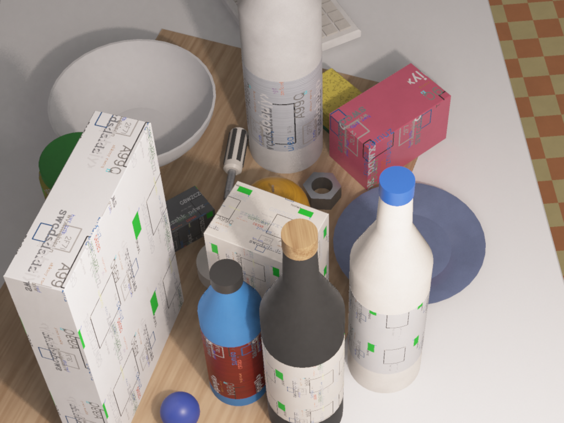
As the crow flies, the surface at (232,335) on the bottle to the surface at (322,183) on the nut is 32 centimetres.
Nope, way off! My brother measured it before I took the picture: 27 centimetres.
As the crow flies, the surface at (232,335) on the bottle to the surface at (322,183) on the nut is 27 centimetres.
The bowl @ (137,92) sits 120 centimetres from the camera.
